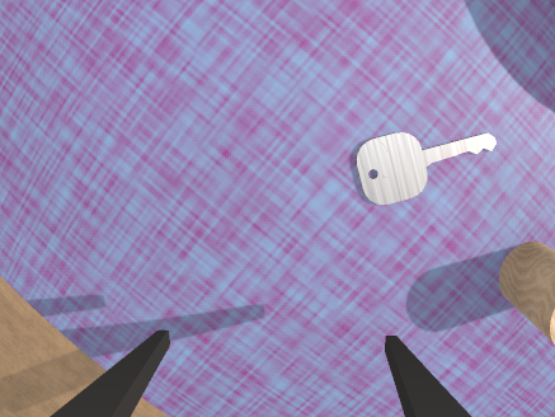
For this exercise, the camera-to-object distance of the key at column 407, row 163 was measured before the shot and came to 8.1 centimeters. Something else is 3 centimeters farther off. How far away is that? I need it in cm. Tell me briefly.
That comes to 11.1 centimeters.
